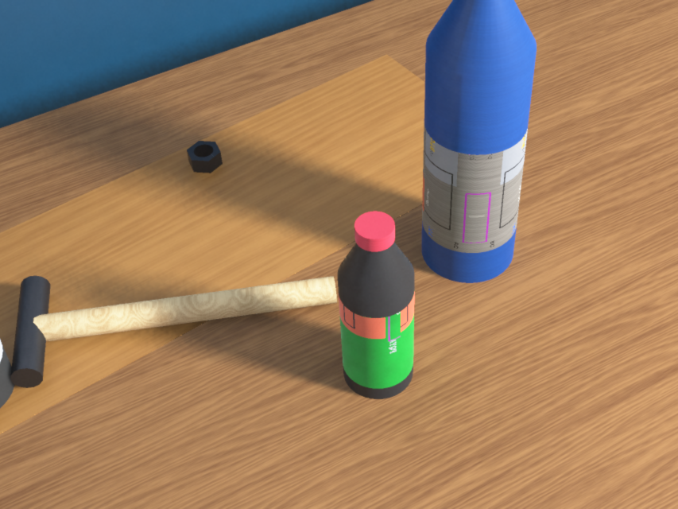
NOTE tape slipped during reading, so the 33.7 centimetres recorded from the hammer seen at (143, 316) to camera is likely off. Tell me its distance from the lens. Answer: 90.5 centimetres
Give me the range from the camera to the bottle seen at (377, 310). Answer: 77.7 centimetres
